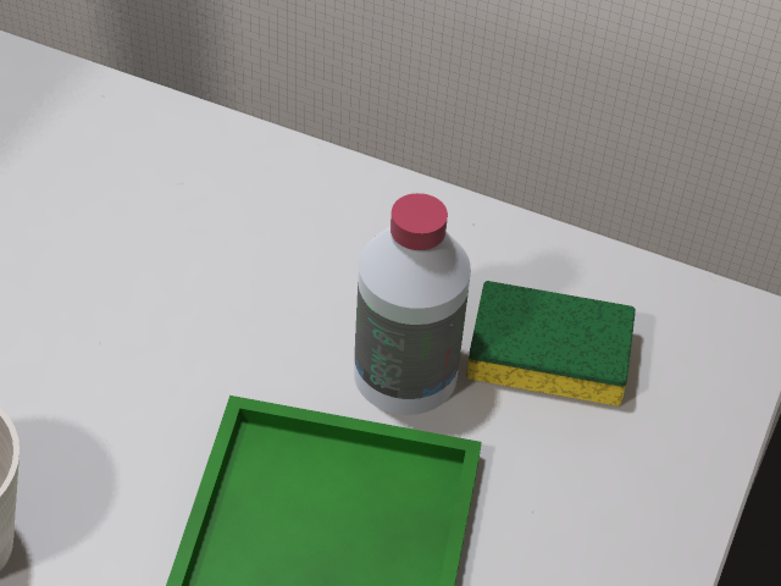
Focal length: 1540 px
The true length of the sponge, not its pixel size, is 9.2 cm.
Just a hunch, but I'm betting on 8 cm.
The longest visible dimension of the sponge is 9.2 cm.
